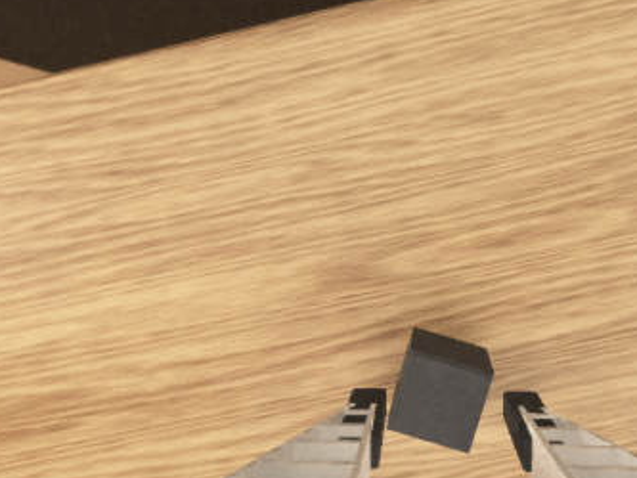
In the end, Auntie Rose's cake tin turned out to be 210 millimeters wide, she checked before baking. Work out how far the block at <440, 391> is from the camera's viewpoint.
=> 180 millimeters
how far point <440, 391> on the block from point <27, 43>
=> 647 millimeters
